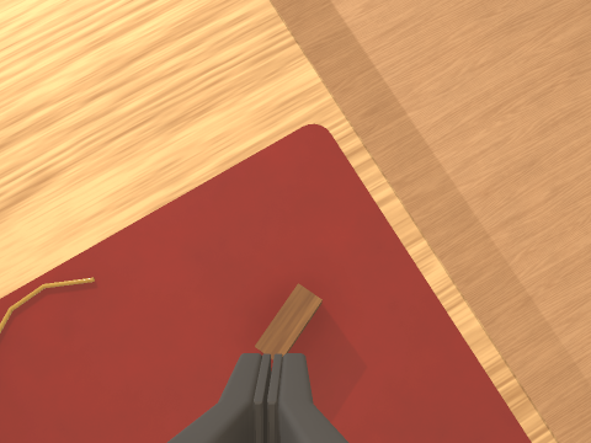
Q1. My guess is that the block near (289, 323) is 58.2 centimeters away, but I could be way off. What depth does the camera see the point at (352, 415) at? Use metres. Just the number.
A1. 0.437

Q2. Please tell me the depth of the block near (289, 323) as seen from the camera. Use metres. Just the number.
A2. 0.429

